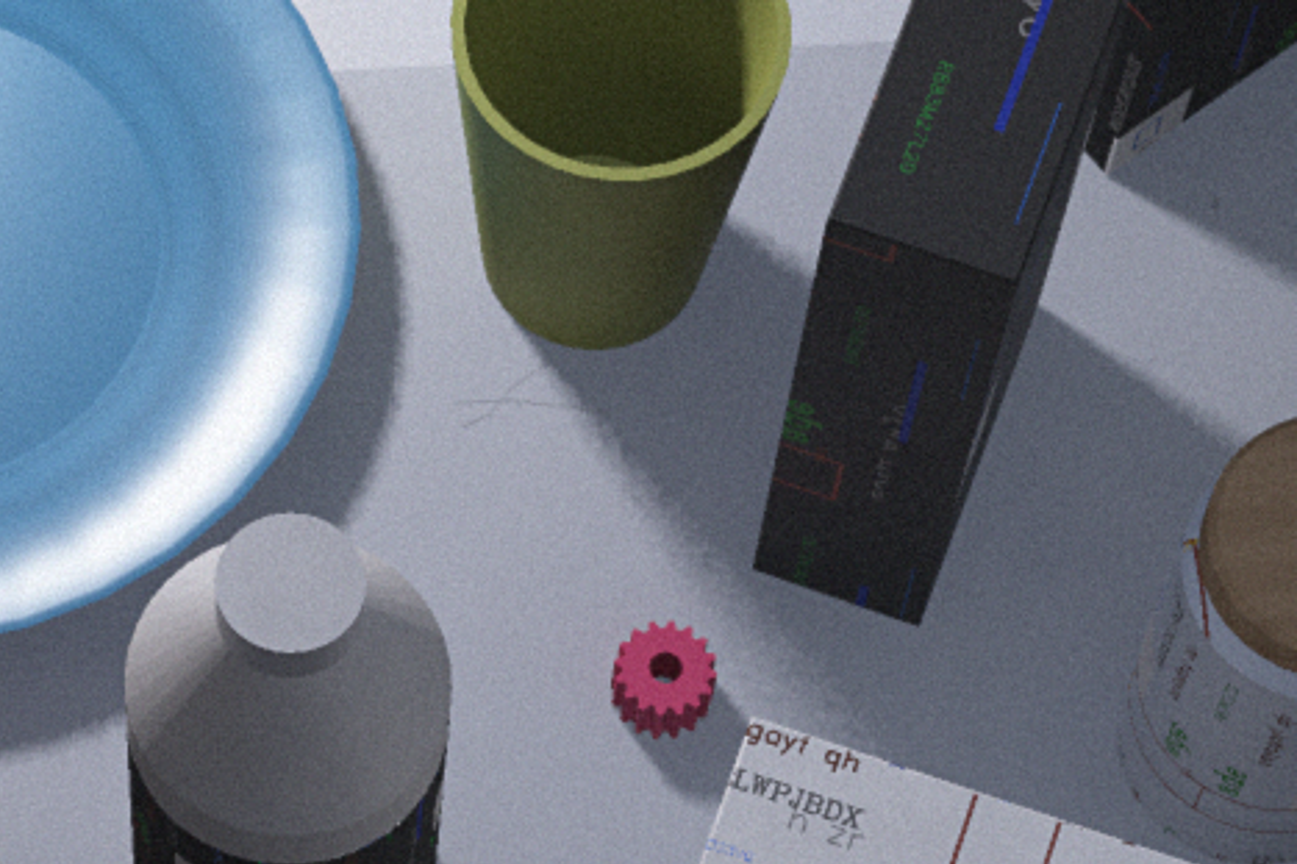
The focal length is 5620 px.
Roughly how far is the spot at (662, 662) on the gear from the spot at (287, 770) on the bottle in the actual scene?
Around 169 millimetres.
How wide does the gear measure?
Around 23 millimetres, I'd say.
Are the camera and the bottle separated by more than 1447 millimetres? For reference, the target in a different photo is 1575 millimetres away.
No
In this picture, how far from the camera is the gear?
Looks like 1277 millimetres.
